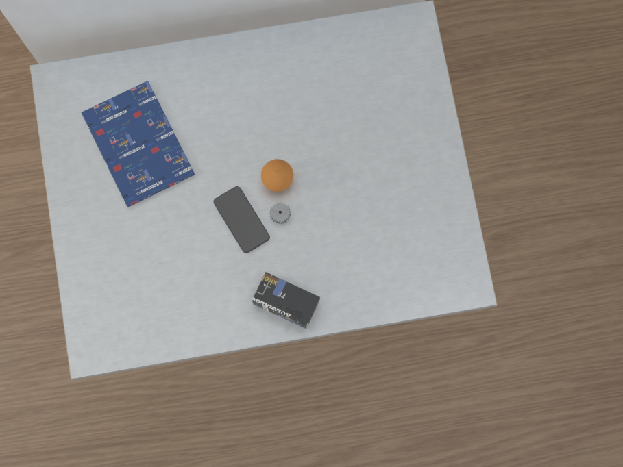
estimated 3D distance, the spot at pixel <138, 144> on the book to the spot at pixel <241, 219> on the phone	0.29 m.
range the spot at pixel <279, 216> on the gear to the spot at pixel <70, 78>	0.59 m.
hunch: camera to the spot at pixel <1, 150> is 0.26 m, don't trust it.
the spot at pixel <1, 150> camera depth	3.31 m.
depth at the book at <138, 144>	2.34 m.
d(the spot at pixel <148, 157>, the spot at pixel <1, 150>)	1.16 m.
